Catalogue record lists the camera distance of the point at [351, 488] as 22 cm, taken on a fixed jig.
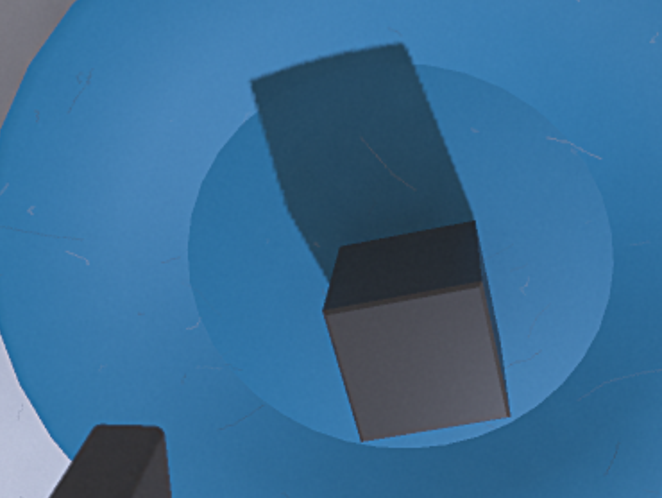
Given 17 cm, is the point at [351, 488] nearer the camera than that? No.
